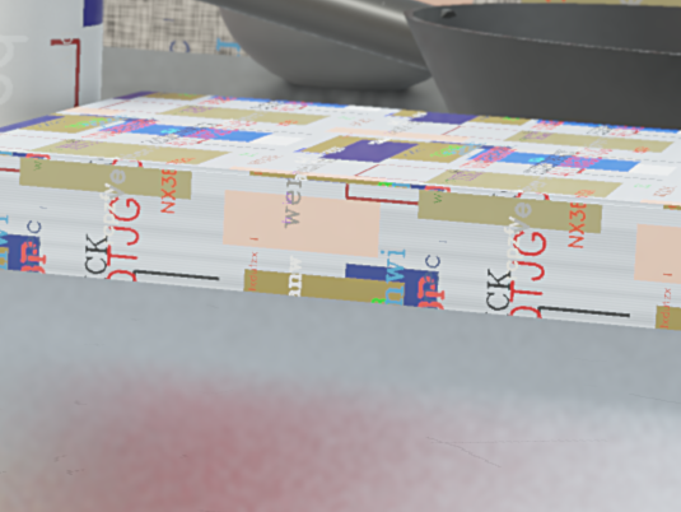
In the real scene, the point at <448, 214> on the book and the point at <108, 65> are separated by 55.2cm, point to point.
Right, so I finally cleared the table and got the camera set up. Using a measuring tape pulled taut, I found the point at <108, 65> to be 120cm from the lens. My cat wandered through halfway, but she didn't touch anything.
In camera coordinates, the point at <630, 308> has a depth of 61.4cm.
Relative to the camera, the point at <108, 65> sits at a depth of 120cm.
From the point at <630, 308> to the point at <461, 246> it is 4.2cm.
